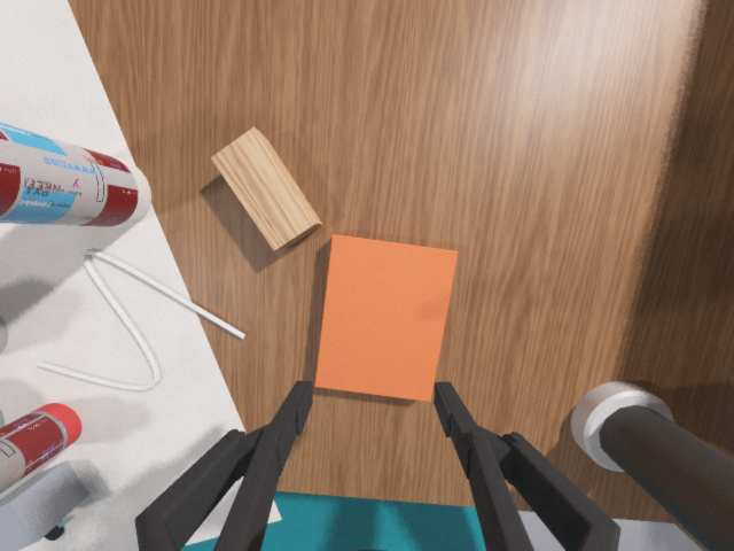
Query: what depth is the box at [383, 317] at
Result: 10 in
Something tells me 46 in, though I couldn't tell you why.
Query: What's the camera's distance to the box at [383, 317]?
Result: 10 in
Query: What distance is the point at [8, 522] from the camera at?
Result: 10 in
